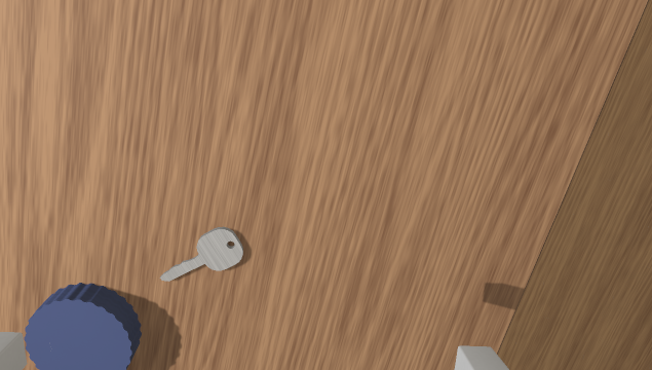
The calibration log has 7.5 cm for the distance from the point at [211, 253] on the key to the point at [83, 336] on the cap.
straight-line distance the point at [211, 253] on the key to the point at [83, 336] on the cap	7.5 cm
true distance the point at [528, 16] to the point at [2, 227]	25.8 cm
